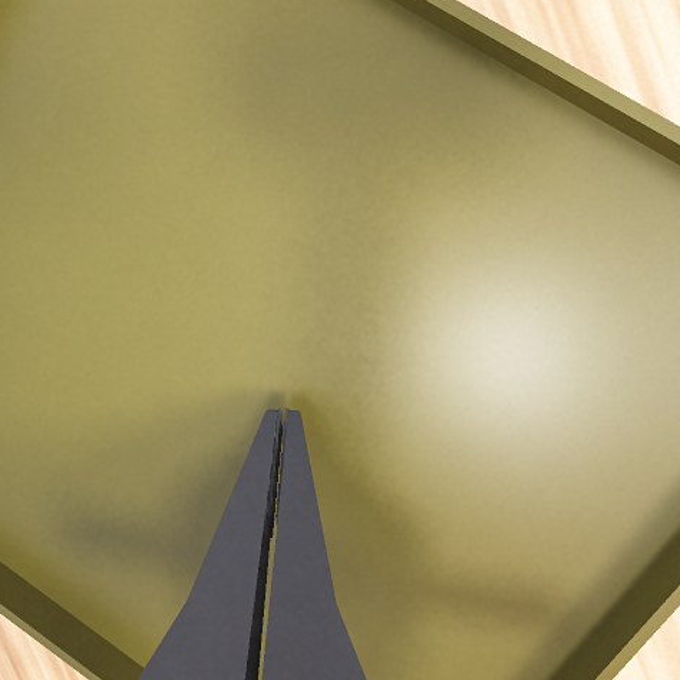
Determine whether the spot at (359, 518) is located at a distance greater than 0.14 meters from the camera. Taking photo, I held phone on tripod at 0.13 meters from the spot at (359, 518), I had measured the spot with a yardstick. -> no
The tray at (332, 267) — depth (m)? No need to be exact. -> 0.12 meters.
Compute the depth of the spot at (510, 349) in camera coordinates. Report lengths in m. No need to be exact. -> 0.12 meters.
